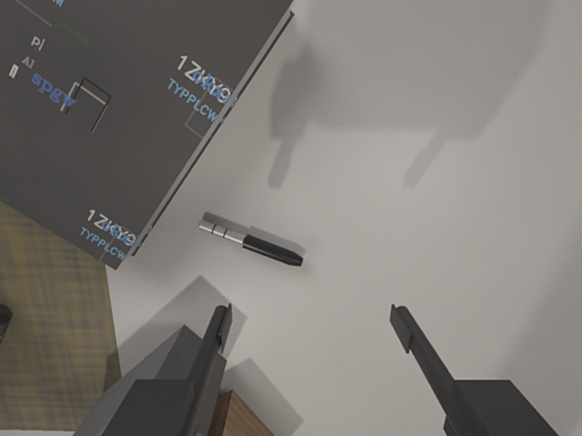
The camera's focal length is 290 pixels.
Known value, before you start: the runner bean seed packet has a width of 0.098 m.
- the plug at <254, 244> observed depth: 0.178 m
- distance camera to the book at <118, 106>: 0.144 m
